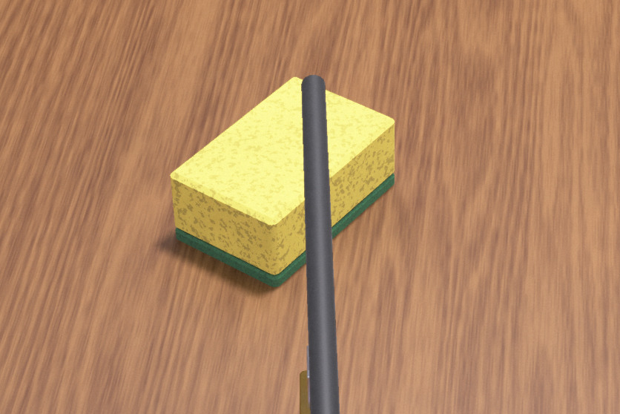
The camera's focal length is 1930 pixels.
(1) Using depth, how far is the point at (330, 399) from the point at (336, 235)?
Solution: 348 millimeters
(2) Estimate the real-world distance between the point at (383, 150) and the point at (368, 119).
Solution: 15 millimeters
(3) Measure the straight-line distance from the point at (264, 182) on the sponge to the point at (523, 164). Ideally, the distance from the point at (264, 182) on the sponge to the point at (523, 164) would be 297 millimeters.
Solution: 130 millimeters
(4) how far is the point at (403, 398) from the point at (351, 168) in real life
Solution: 111 millimeters
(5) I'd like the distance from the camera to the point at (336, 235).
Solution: 822 millimeters
